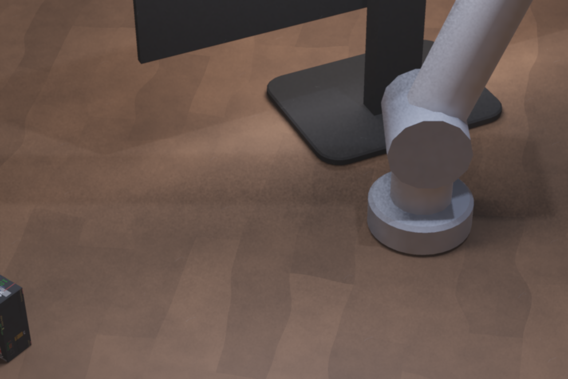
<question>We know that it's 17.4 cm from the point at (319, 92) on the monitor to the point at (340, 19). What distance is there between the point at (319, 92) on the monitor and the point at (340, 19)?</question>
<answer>It's 17.4 cm.</answer>
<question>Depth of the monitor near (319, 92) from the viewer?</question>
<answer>Depth: 149.8 cm.</answer>
